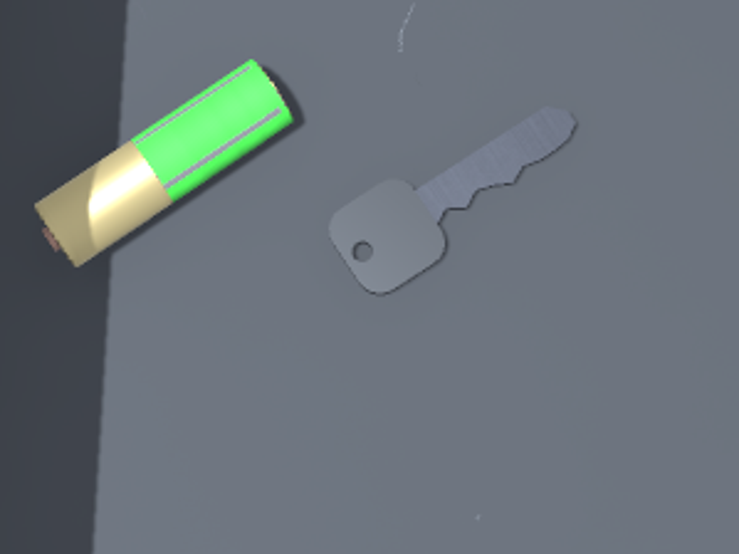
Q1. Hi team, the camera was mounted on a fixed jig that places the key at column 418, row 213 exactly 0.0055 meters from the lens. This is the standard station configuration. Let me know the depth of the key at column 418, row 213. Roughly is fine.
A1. I think there's been a mix-up: it looks like 0.57 meters, not 0.0055 meters.

